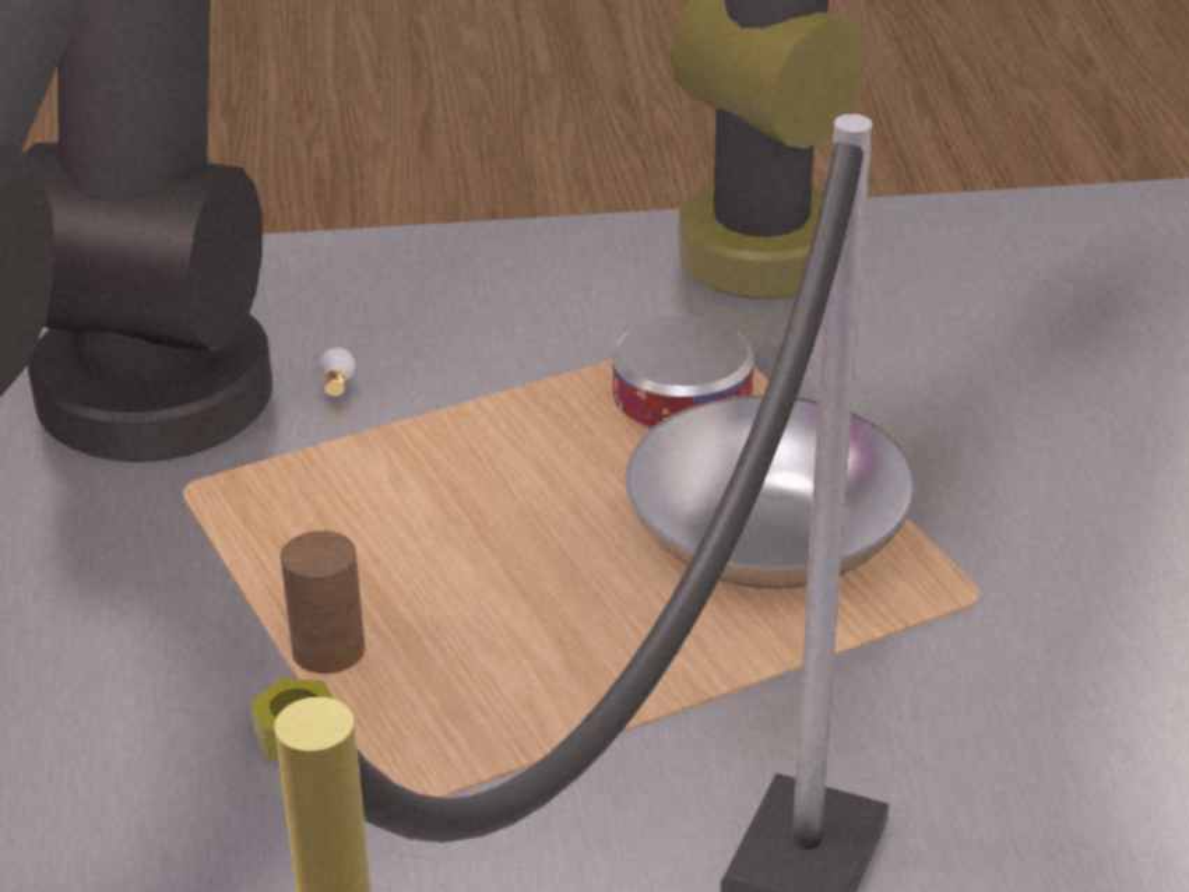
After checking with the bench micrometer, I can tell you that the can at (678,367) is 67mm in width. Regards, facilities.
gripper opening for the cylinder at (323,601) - 29mm
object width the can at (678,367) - 67mm
